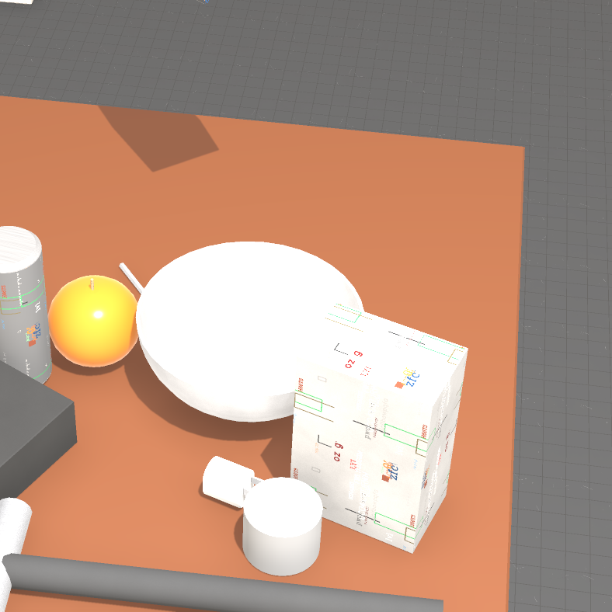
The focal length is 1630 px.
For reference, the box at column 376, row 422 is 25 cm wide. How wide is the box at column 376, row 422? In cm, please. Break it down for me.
Actual size = 25.0 cm, as given
Answer: 25.0 cm
